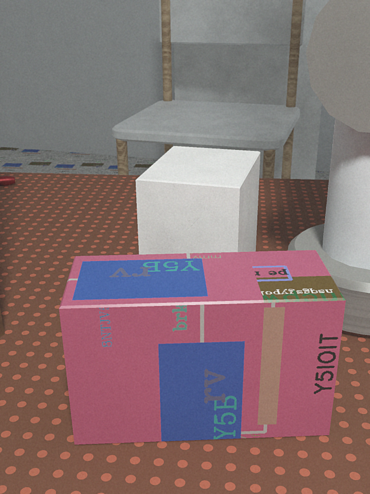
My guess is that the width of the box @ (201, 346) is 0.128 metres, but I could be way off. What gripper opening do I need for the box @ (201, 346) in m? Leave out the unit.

0.114

